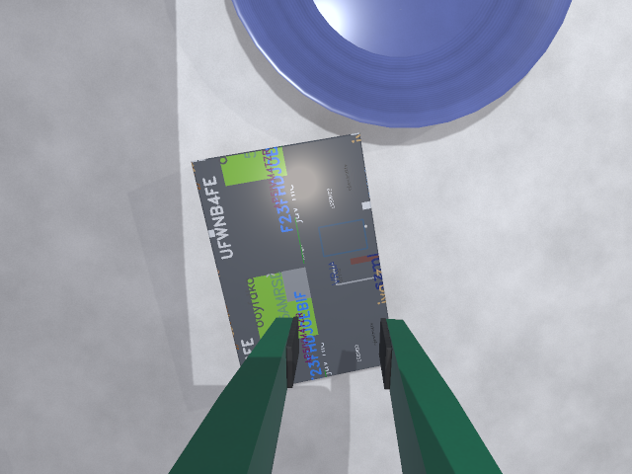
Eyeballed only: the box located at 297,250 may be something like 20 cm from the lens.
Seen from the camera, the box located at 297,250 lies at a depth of 24.9 cm.
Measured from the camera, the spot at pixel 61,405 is 29.6 cm away.
